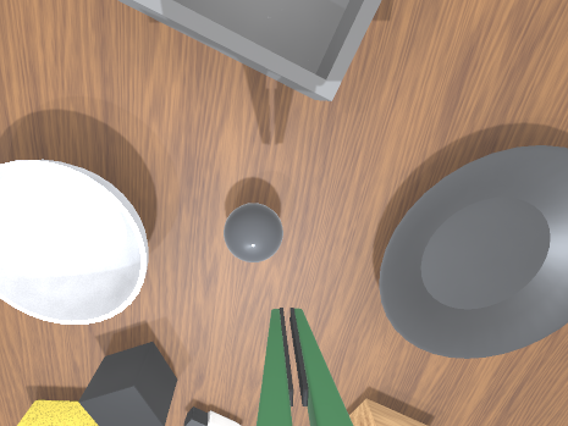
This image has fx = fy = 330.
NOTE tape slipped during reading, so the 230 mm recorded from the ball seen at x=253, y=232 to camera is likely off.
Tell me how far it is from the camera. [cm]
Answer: 17.4 cm.
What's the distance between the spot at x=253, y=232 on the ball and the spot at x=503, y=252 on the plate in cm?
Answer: 16.9 cm.
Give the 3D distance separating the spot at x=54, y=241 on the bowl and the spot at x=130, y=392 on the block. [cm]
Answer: 10.9 cm.
